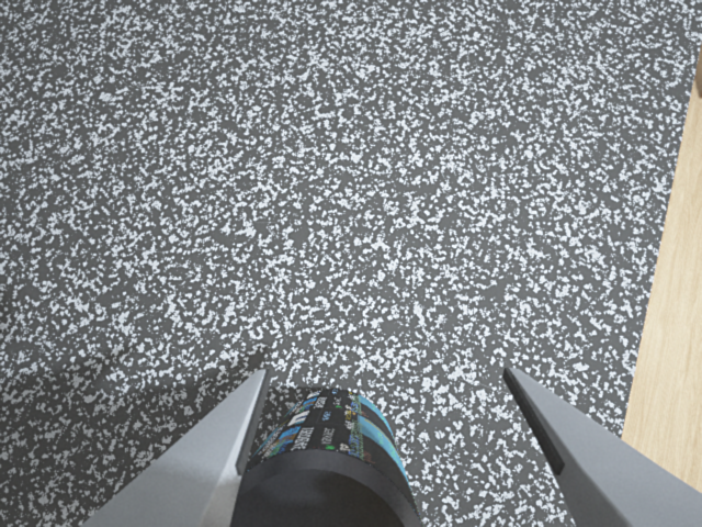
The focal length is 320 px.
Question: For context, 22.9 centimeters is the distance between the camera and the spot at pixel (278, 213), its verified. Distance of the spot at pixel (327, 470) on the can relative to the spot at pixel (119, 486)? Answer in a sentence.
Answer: It comes to 18.4 centimeters.

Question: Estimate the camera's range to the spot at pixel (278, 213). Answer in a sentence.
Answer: The depth is 22.9 centimeters.

